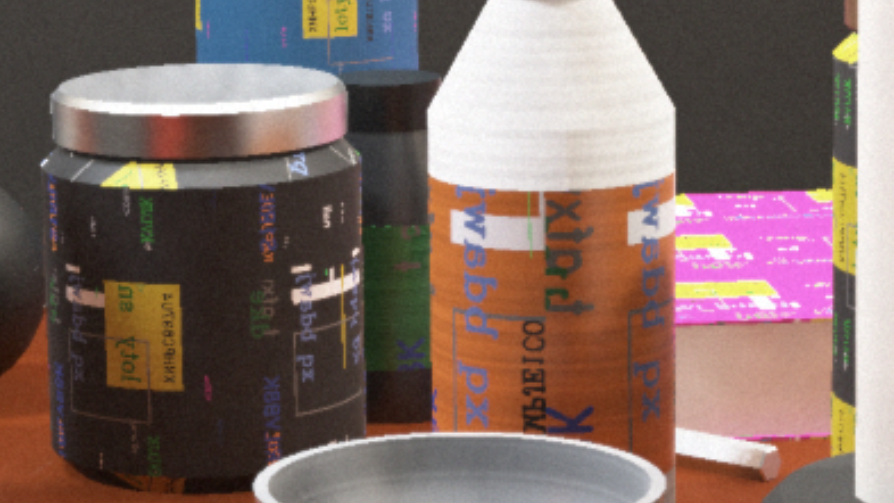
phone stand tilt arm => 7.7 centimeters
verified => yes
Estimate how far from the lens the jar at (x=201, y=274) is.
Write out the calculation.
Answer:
Actual size ≈ 11.6 cm
Endpoints: (199, 64), (207, 492)
Apparent size = sqrt((207 - 199)^2 + (492 - 64)^2) = 428 px
Focal length ≈ 3600 px
Distance from the camera = focal length * actual size / apparent size = 3600 * 11.6 / 428 = 97.6 cm
